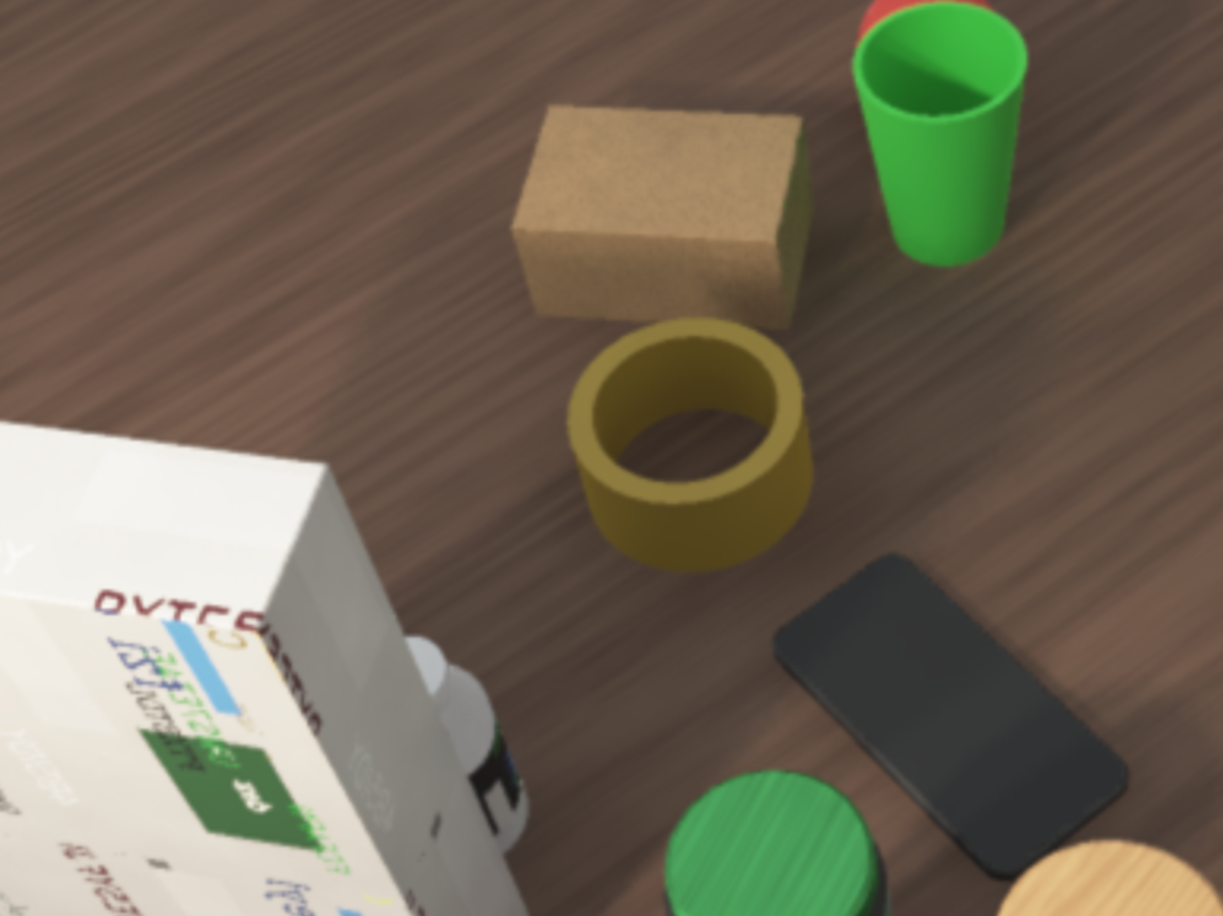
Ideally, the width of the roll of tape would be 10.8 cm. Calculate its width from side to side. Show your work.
Distance ≈ 86.3 cm
Edges: (579, 473), (804, 417)
Size in pixels = √((804 - 579)² + (473 - 417)²) = 232 px
Focal length ≈ 2160 px
True size = distance × size in pixels / focal length = 86.3 × 232 / 2160 = 9.3 cm
